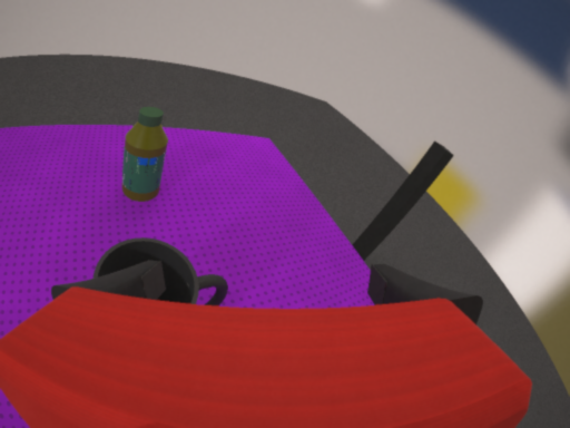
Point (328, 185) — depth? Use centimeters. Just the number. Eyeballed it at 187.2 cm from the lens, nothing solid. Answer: 248.4
